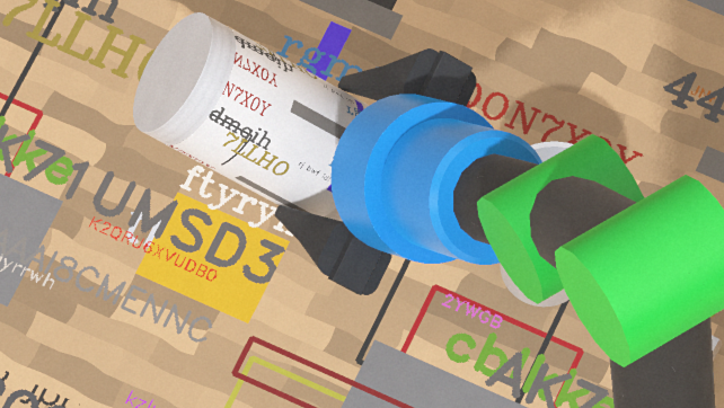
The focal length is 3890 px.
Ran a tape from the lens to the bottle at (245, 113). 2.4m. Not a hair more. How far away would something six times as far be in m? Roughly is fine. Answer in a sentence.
That would be 14.4m.

